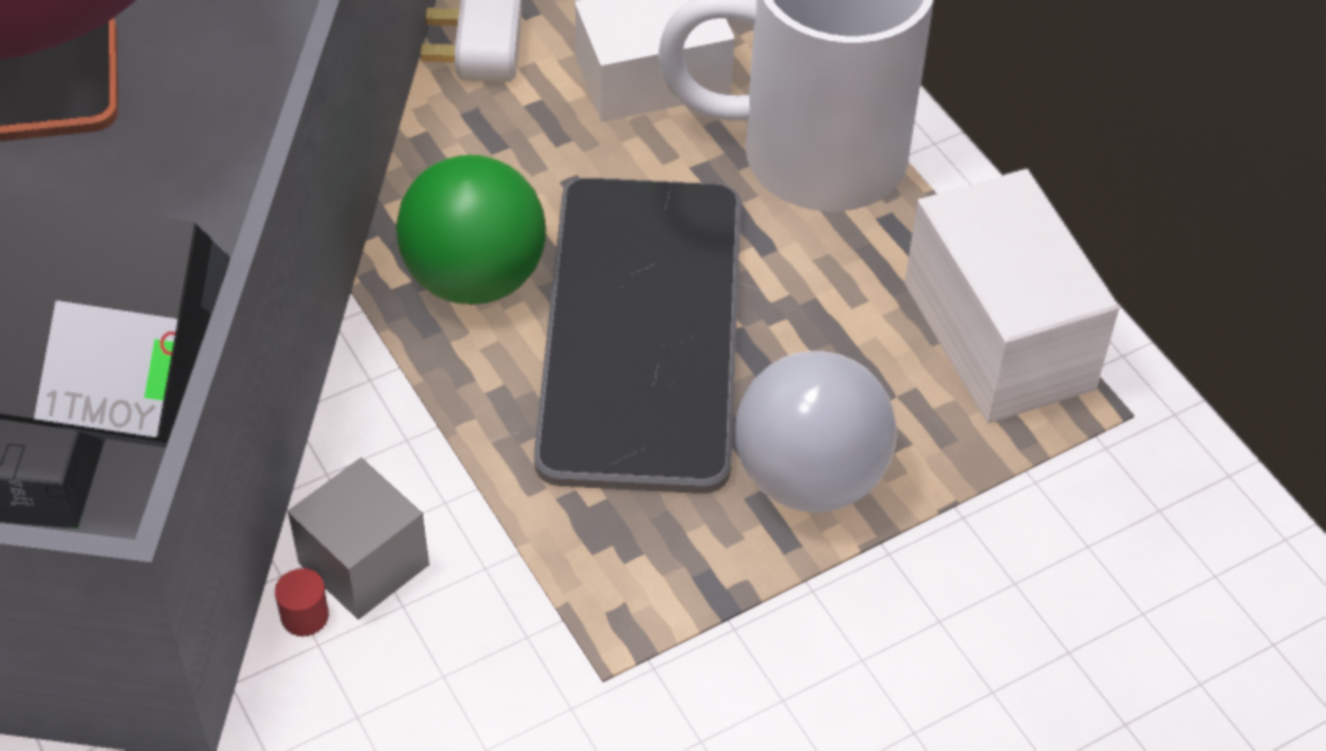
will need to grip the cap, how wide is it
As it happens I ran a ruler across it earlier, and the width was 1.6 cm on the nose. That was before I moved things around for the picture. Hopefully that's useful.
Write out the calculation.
Actual span = 1.6 cm (as stated)
There's nothing to calculate: the width is 1.6 cm.
